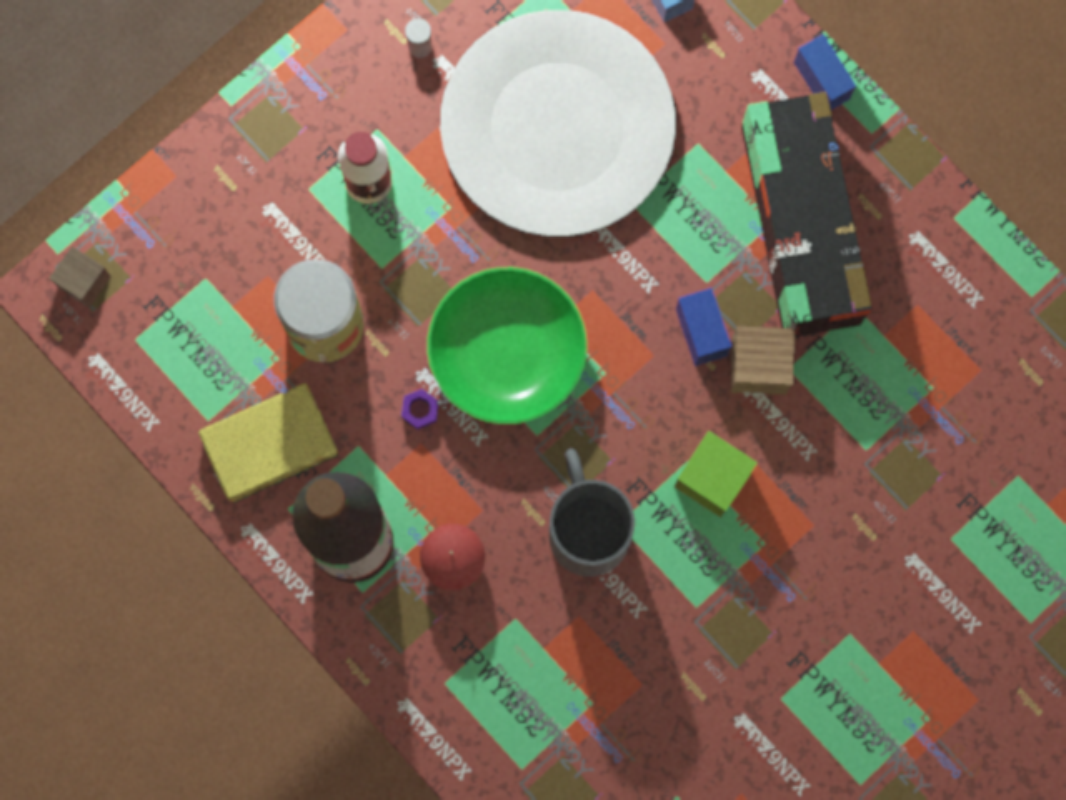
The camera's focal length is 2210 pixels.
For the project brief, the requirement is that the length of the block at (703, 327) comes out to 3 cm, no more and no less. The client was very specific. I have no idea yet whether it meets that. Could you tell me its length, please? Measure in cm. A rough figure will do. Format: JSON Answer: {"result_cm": 7}
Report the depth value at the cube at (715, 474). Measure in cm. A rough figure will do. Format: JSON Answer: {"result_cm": 202}
